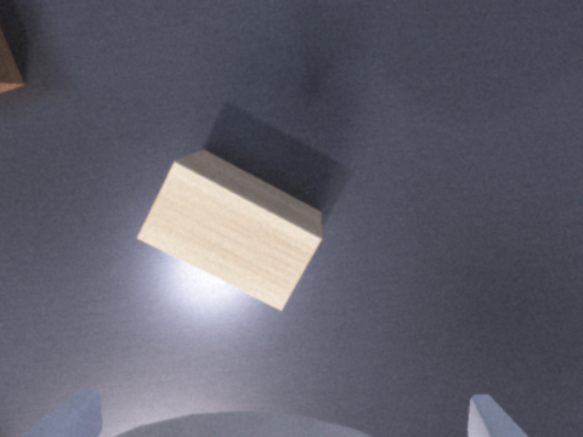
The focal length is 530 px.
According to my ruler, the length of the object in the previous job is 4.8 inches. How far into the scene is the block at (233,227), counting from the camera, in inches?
9.3 inches
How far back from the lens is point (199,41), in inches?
11 inches
